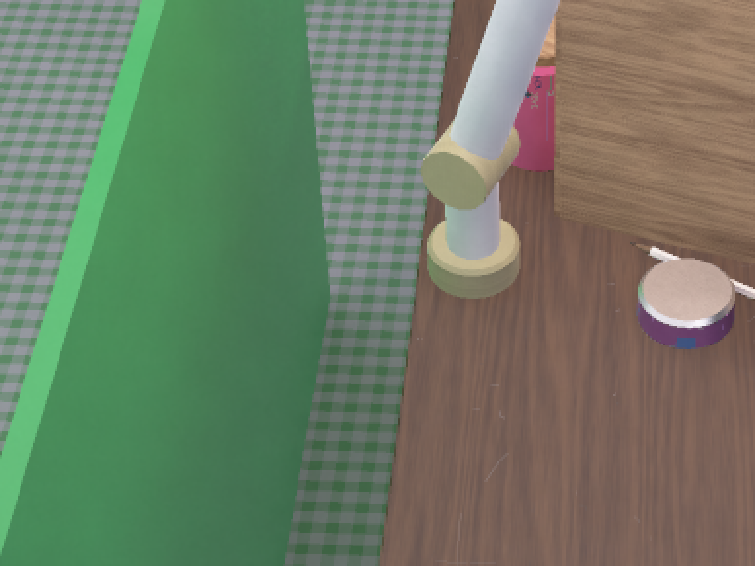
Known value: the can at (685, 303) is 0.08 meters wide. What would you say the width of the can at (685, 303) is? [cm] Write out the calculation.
Real size: about 8.0 cm (your figure)
There's nothing to calculate: the width is 8.0 cm.
